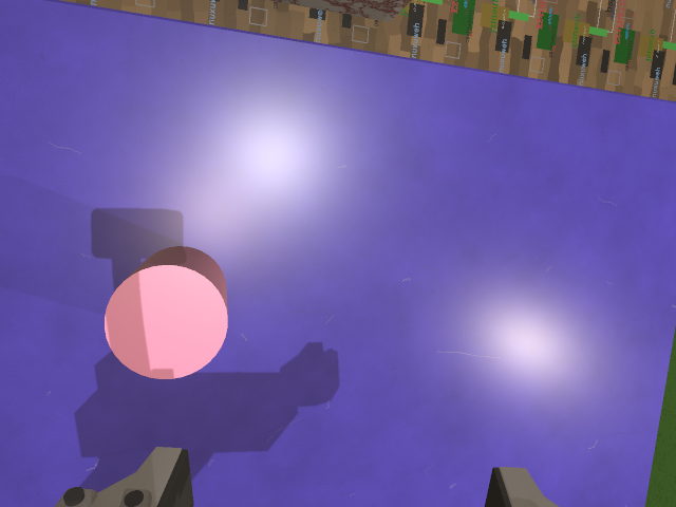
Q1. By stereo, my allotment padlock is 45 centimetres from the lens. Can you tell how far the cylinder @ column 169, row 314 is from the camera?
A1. 23.3 centimetres.

